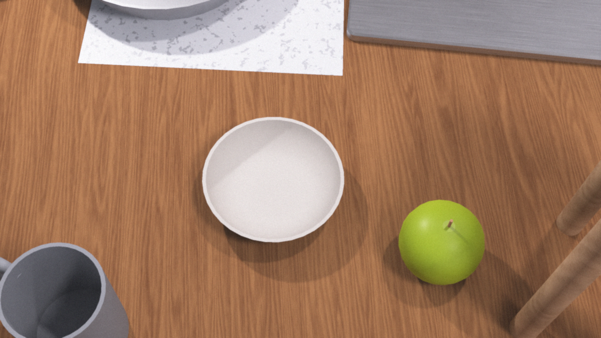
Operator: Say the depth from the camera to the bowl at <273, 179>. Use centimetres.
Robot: Roughly 68.9 cm.
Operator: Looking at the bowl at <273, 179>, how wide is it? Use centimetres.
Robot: Roughly 12.2 cm.
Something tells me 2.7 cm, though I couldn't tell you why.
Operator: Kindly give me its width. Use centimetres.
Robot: Roughly 12.2 cm.
